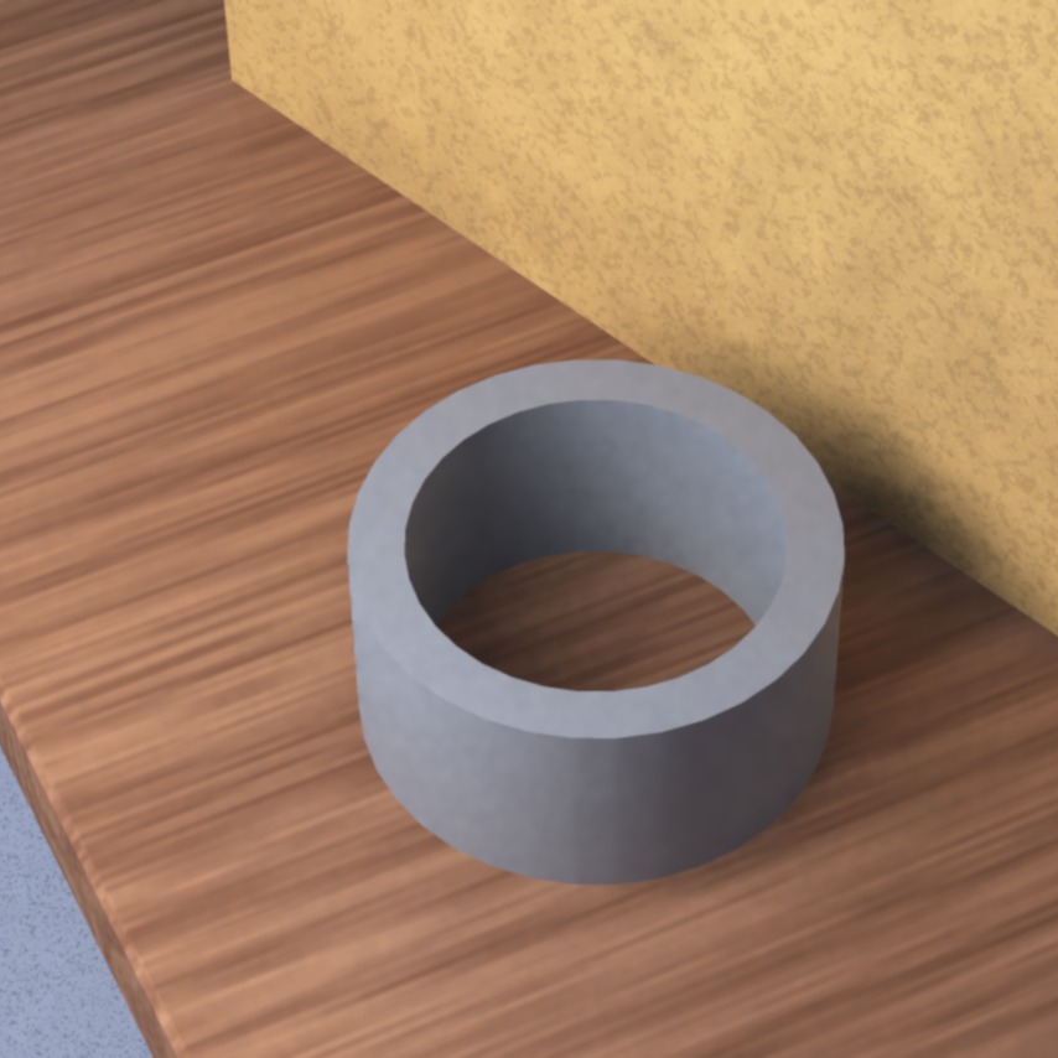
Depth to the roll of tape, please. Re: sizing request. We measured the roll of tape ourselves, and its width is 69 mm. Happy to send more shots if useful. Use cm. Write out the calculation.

Physical size = 6.9 cm (your figure)
Edges: (352, 621), (839, 621)
Size in the image = 839 − 352 = 487 px
Focal length ≈ 3840 px
Depth = focal length × physical size / size in the image = 3840 × 6.9 / 487 = 54.4 cm
